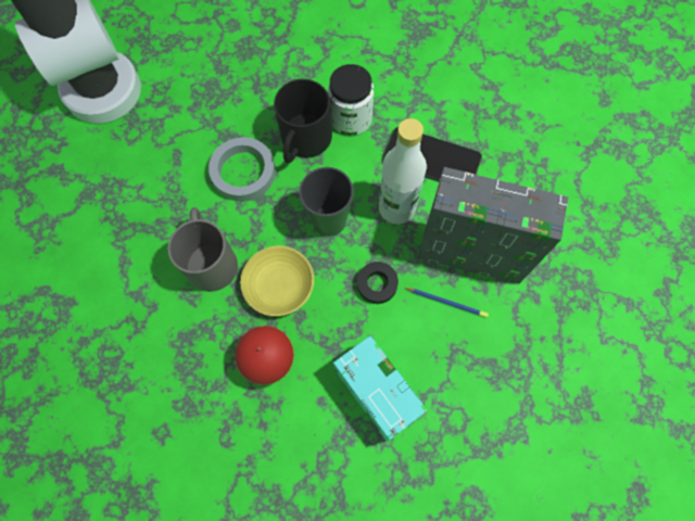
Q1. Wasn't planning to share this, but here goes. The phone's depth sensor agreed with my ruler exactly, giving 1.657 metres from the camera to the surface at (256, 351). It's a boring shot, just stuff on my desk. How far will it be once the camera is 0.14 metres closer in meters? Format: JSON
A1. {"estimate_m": 1.517}

